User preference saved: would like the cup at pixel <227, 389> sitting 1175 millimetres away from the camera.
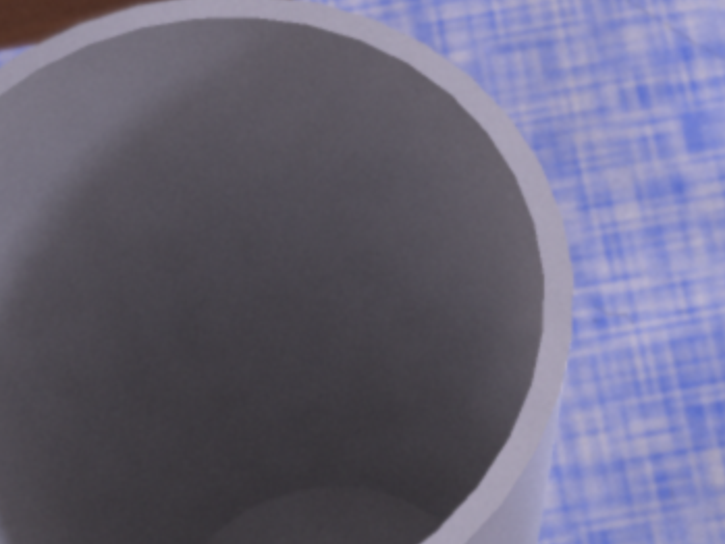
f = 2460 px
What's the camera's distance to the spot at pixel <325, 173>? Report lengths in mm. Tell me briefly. Somewhere near 295 millimetres.
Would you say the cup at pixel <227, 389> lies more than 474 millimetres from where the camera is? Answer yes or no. no
